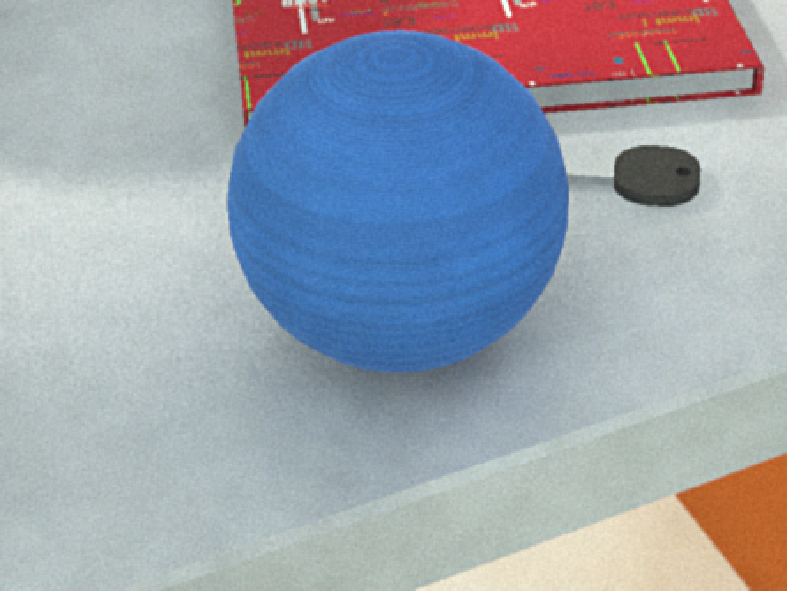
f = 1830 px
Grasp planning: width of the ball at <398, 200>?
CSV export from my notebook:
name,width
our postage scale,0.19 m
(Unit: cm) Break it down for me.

Distance from the camera ≈ 38.0 cm
Endpoints: (278, 322), (518, 82)
Size in pixels = √((518 - 278)² + (322 - 82)²) = 339 px
True size = distance from the camera × size in pixels / focal length = 38.0 × 339 / 1830 = 7.0 cm
